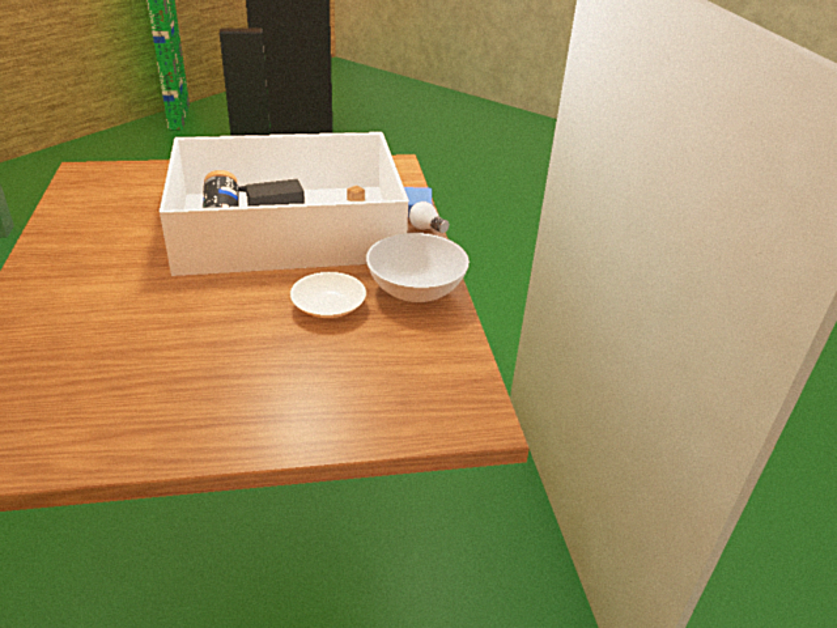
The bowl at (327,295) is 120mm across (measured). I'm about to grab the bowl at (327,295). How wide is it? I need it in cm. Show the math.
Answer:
Actual size ≈ 12.0 cm, as given
No estimate is needed, so the answer is 12.0 cm.
